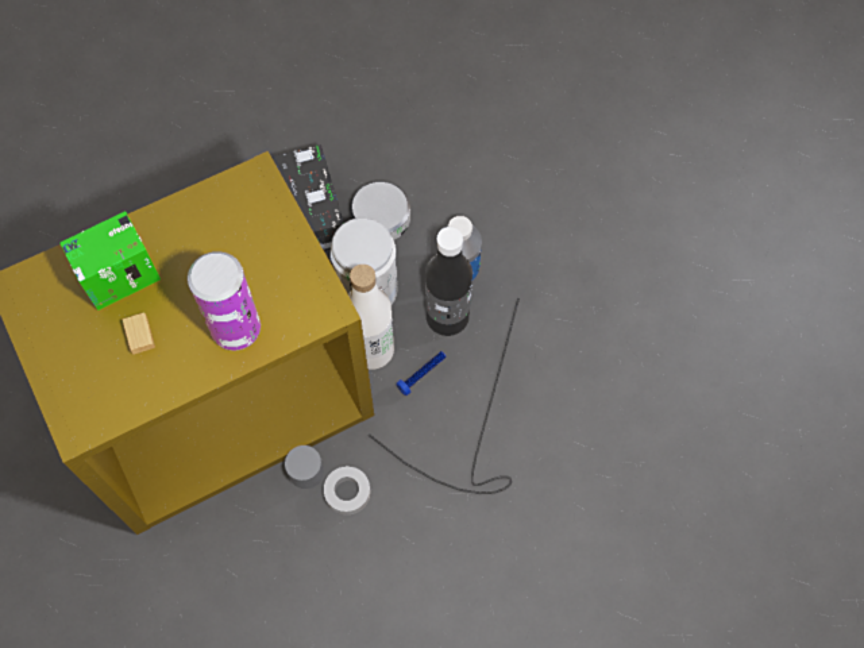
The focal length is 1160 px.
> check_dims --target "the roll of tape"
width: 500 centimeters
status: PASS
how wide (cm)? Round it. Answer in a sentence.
That 500 centimeters doesn't fit this picture. I'd estimate 6 centimeters.
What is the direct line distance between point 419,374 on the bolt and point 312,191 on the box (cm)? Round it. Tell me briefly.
Straight line: 30 centimeters.
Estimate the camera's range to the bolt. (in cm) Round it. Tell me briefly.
Close to 154 centimeters.
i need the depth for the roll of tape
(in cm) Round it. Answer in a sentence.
The depth is 148 centimeters.
